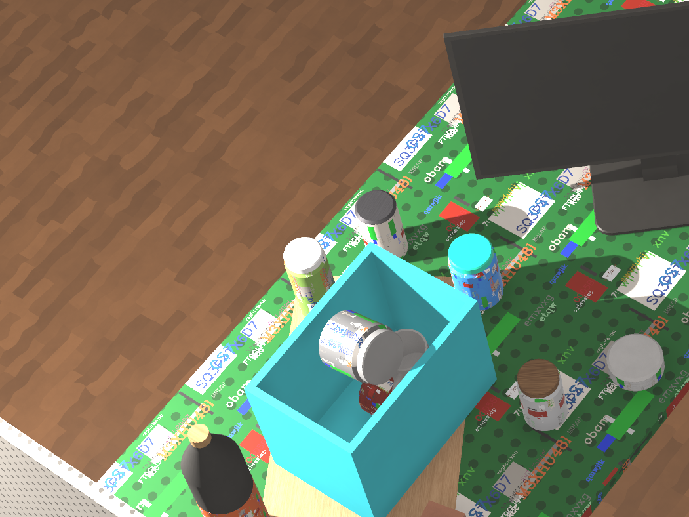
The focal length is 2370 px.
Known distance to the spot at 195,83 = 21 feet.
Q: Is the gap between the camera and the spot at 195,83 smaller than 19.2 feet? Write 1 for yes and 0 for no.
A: 0
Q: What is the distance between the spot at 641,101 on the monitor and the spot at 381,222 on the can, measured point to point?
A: Straight line: 1.8 feet.
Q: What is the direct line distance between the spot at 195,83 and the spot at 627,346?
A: 7.8 feet
